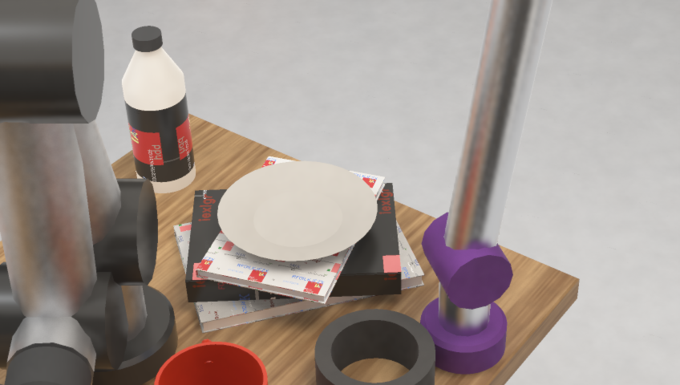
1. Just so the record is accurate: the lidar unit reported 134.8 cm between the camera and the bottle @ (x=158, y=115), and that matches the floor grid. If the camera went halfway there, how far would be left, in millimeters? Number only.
674
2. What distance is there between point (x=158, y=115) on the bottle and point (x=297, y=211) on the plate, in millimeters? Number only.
195
